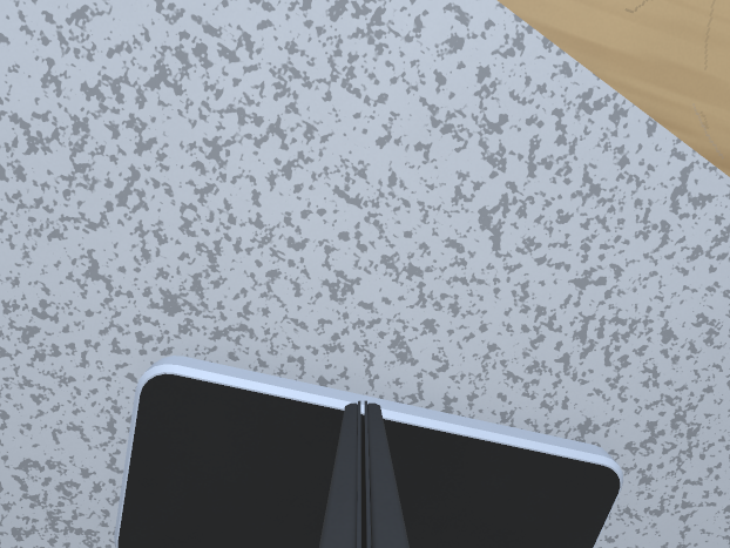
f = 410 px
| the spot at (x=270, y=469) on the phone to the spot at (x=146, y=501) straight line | 3.7 cm |
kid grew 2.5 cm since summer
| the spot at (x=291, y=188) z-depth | 10.4 cm |
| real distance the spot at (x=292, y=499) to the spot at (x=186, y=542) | 3.5 cm |
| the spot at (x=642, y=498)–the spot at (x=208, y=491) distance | 13.4 cm |
